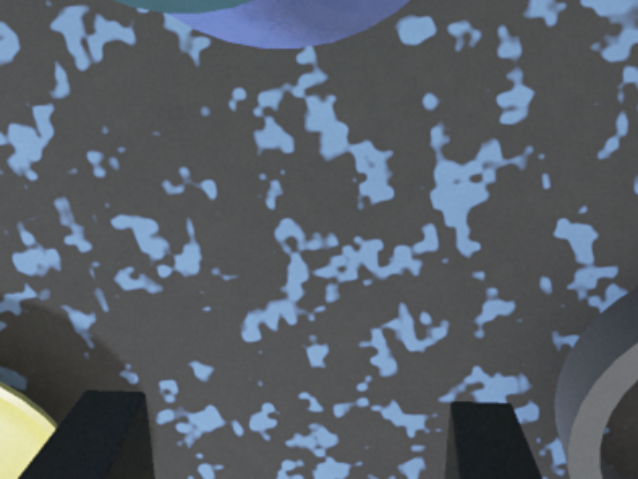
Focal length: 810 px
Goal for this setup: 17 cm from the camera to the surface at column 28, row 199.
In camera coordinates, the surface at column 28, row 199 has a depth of 24 cm.
